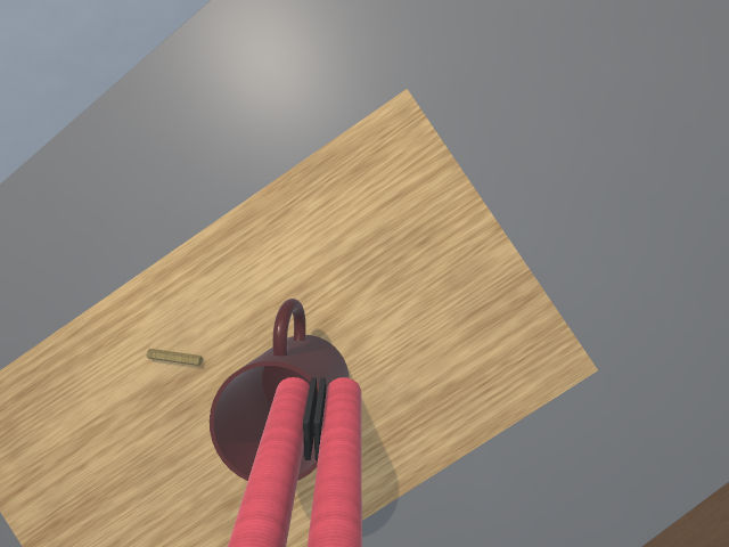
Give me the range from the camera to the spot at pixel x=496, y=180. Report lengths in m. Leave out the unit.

0.387

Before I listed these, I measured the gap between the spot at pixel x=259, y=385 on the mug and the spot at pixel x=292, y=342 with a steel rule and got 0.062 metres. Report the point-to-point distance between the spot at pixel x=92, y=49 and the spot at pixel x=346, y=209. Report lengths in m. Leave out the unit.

0.605

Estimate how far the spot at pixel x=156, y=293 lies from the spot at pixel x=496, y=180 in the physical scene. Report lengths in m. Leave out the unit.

0.325

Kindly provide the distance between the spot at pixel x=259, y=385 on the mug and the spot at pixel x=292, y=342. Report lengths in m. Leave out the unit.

0.062

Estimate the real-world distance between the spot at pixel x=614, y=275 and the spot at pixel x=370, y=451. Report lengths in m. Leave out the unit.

0.266

